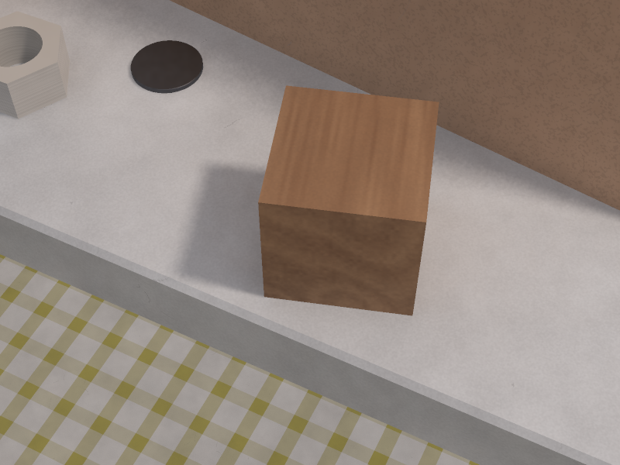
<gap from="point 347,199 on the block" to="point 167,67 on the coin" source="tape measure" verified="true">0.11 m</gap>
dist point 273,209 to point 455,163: 0.08 m
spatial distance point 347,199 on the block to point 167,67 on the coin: 0.11 m
